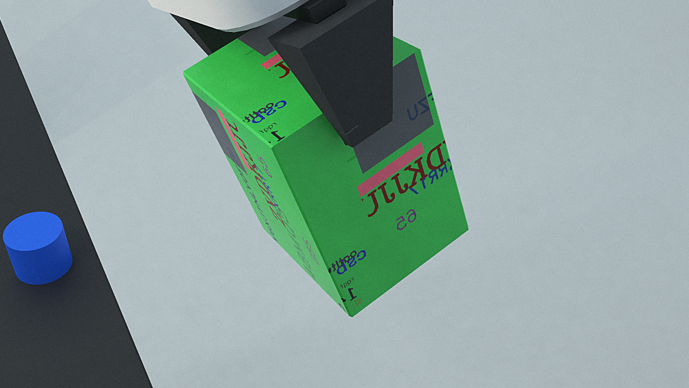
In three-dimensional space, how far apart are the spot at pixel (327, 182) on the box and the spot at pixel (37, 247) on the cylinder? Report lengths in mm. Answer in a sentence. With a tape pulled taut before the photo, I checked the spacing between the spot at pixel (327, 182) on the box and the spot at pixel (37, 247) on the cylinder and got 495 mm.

I get 495 mm.

